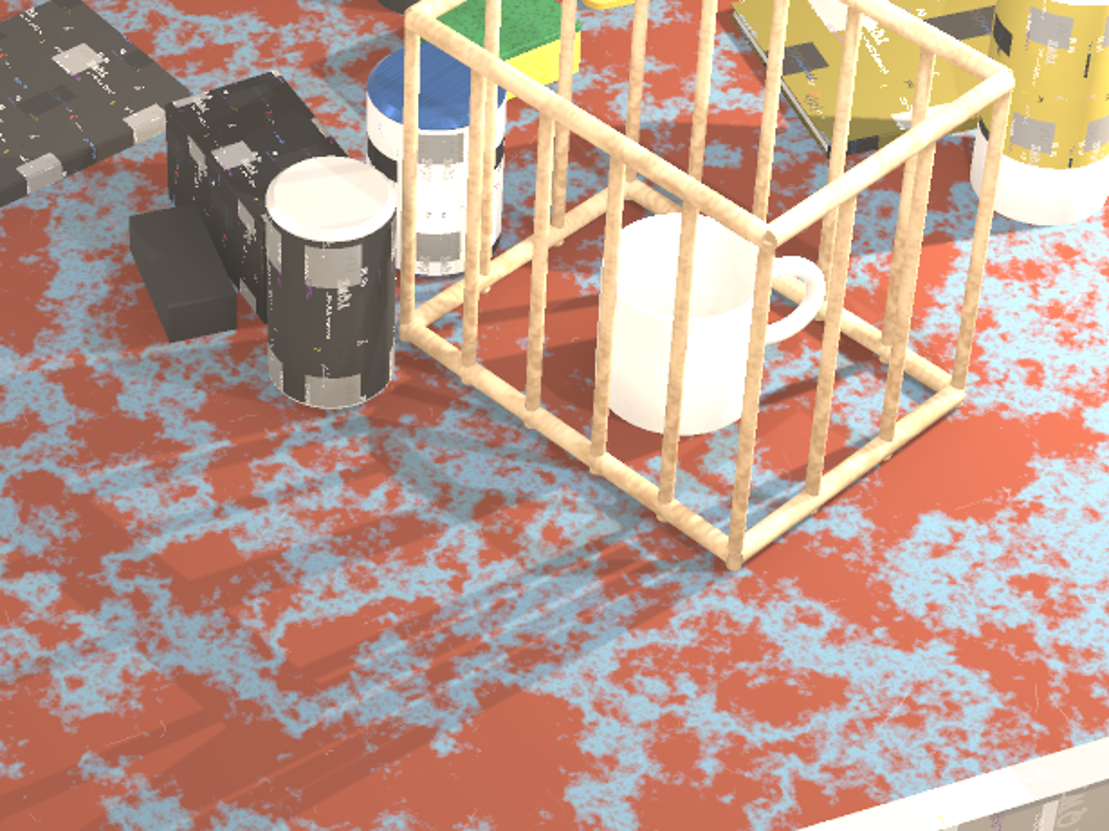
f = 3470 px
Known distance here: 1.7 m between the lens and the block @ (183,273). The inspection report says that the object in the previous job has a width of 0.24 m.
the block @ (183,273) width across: 0.04 m
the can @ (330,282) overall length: 0.12 m
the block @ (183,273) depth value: 1.7 m
